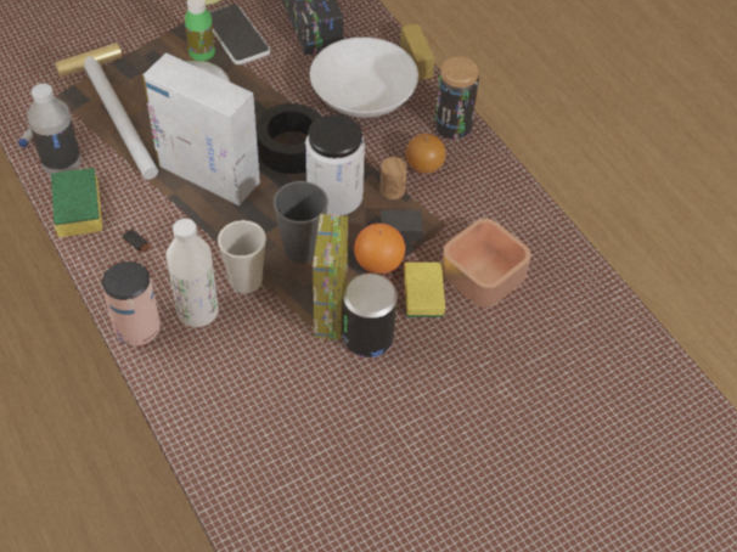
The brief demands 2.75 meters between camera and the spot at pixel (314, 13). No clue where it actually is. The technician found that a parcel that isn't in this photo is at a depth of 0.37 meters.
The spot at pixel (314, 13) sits 2 meters from the camera.
